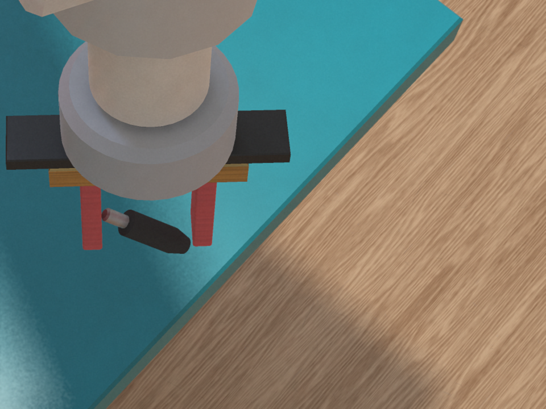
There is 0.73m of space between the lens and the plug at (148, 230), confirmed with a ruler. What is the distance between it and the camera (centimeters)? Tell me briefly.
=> Based on your figure, 73 centimetres.
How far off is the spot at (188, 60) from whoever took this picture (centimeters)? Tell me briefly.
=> 60.2 centimetres.
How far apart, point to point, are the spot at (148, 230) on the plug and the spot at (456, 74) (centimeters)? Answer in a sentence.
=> It comes to 126.6 centimetres.
